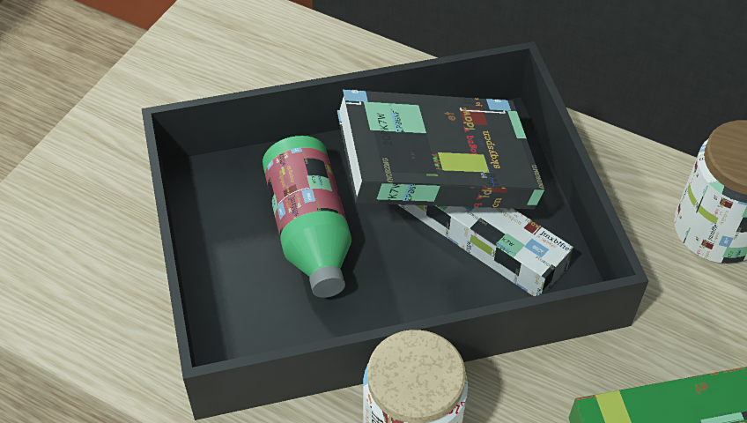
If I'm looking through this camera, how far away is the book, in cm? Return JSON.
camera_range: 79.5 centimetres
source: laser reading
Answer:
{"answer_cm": 79.5}
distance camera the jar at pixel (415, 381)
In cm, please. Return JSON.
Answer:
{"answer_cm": 67.1}
